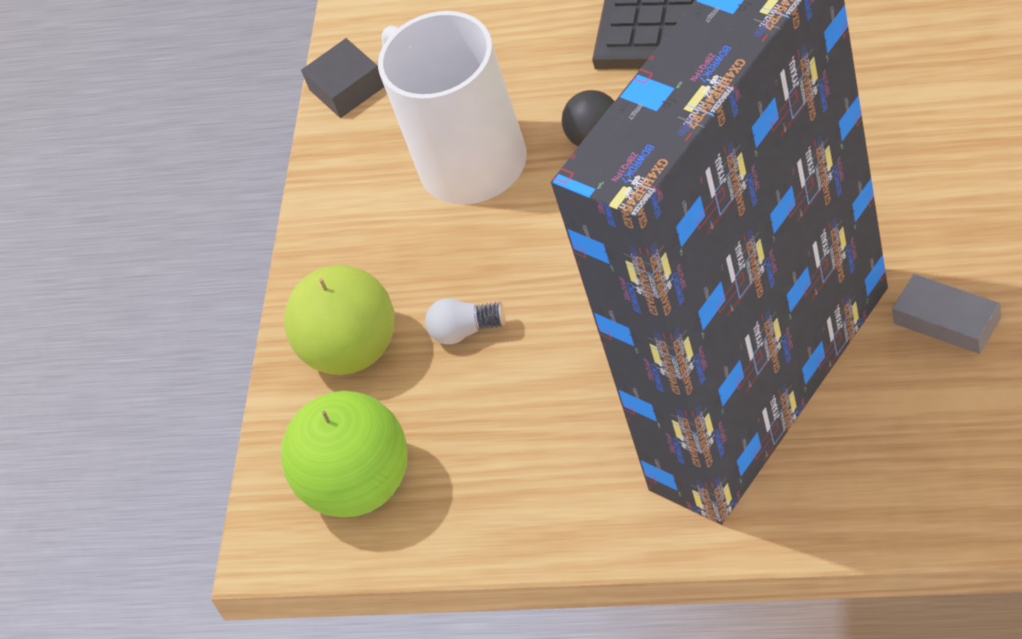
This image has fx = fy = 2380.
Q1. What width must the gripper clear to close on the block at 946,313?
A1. 0.1 ft.

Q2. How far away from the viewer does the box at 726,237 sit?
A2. 4.1 ft.

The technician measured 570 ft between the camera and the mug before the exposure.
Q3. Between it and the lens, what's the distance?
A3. That 570 ft doesn't fit this picture. I'd estimate 5 ft.

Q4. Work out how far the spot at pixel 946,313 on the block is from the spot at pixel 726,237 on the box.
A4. 0.8 ft.

